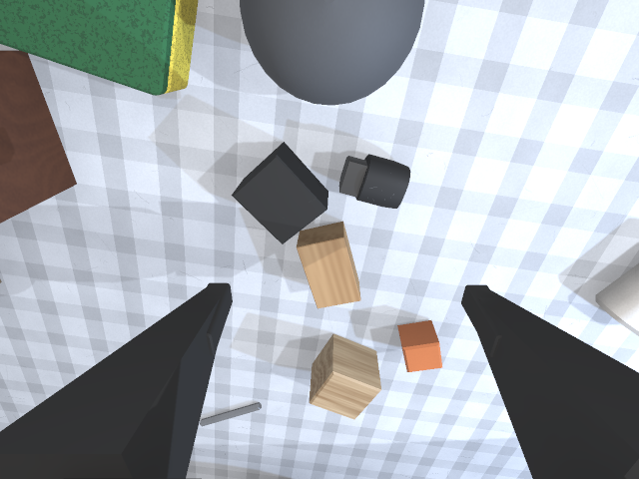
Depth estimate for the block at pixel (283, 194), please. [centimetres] Maybe 14.5 cm.
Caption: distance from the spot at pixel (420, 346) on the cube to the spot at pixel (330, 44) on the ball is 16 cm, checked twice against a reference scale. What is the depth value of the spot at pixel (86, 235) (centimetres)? That's 19.1 cm.
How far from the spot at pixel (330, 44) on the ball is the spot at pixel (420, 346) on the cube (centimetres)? 16 cm
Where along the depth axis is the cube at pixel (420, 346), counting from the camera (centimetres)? That's 19.3 cm.
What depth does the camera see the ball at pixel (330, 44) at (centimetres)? That's 9.3 cm.
